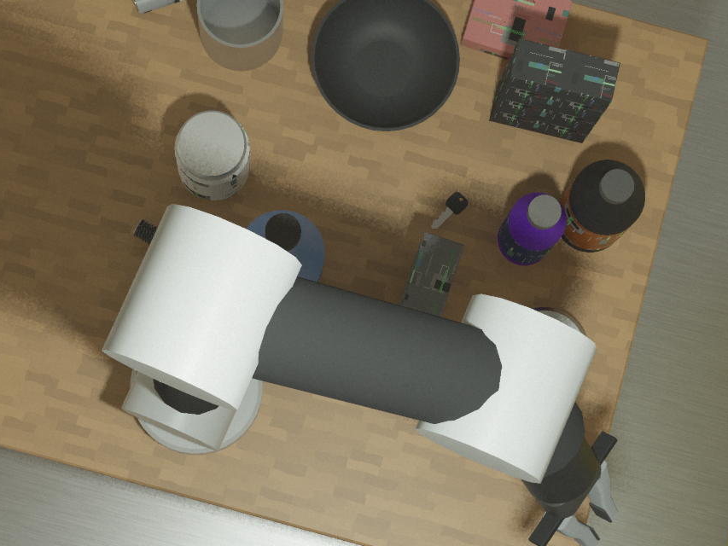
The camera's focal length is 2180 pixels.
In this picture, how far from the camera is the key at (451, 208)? about 2.13 metres
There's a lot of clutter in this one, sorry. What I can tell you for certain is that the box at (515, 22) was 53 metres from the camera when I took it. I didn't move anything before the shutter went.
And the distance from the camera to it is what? 53 metres can't be right. It looks like about 2.13 metres.
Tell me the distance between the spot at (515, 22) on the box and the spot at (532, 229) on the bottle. about 0.25 metres
